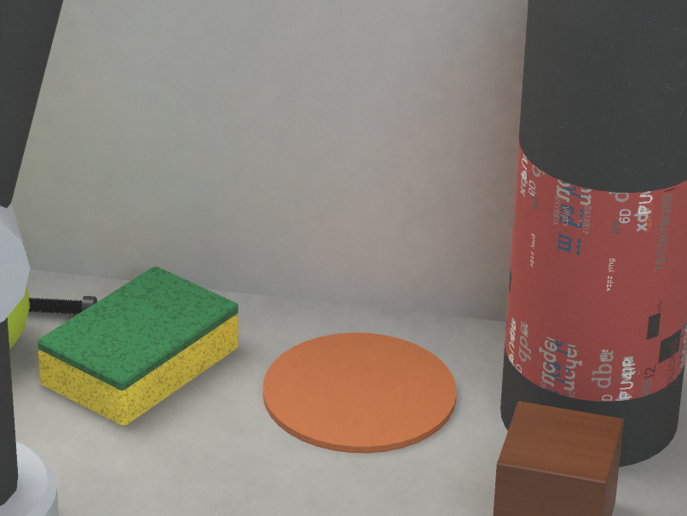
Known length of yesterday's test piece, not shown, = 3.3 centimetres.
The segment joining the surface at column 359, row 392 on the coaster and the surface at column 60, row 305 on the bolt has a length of 16.9 centimetres.
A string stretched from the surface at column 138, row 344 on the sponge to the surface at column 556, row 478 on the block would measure 23.3 centimetres.
